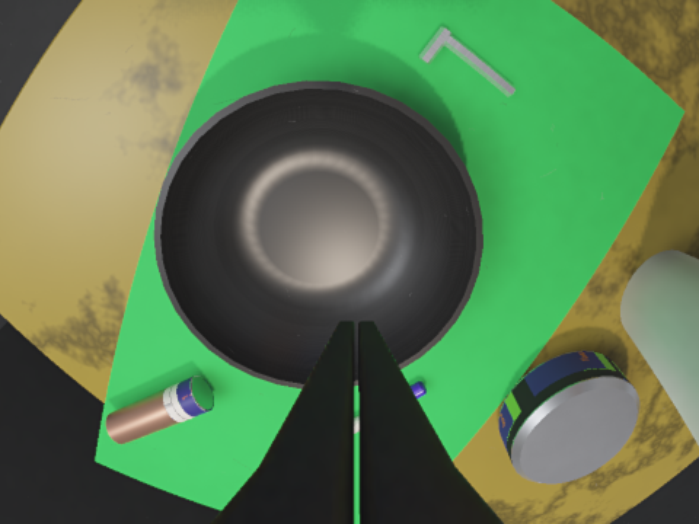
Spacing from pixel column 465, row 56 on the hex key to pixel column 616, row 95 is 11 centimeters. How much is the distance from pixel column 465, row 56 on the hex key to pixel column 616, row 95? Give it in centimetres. The segment joining pixel column 465, row 56 on the hex key and pixel column 616, row 95 has a length of 11 cm.
